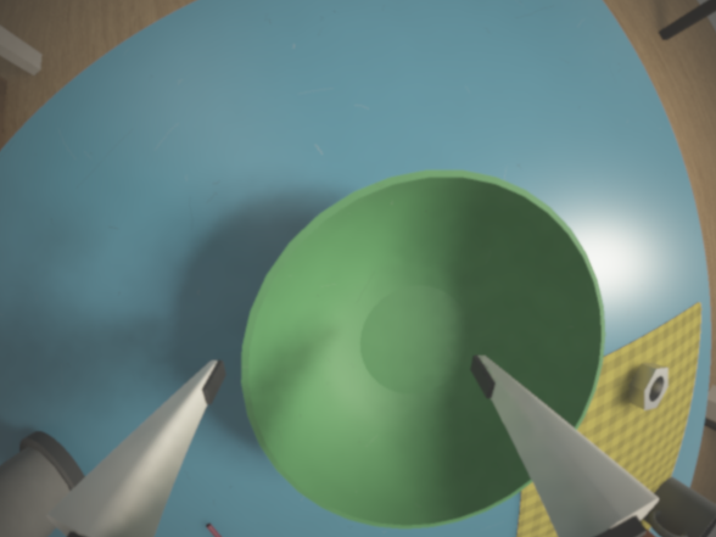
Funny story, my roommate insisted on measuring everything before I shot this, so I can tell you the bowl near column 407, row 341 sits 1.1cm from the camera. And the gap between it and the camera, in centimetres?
Roughly 18.6cm. The 1.1cm figure must have the wrong number or unit.
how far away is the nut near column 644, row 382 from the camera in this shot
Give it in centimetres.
I'd say 18.8cm.
